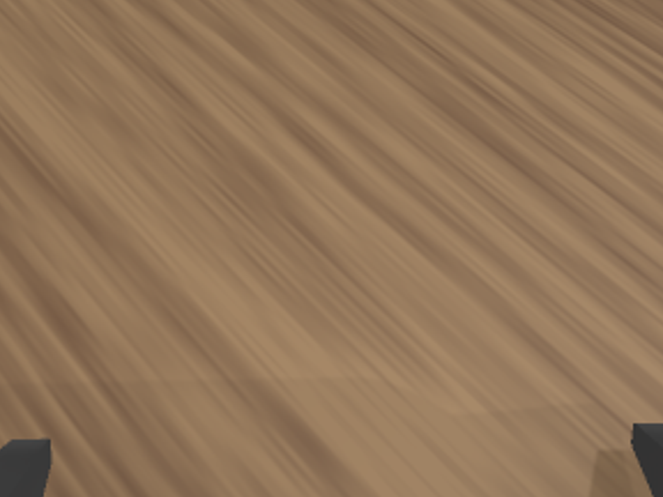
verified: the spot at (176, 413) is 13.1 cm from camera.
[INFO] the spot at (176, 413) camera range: 13.1 cm
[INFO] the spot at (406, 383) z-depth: 13.4 cm
